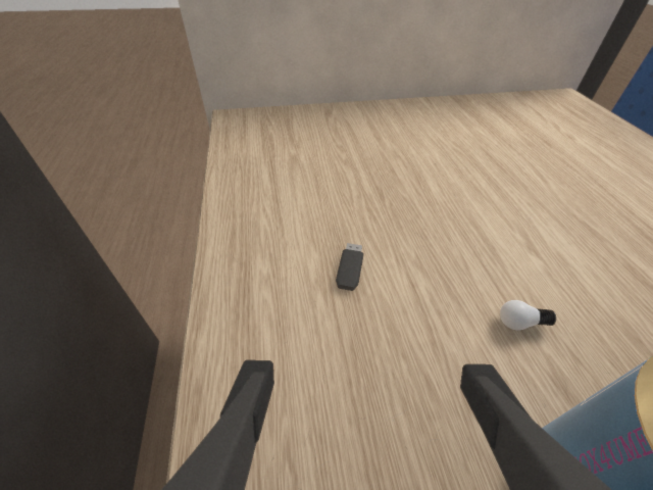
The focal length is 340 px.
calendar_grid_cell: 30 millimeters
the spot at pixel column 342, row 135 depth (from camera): 458 millimeters.
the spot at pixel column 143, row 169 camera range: 1520 millimeters.
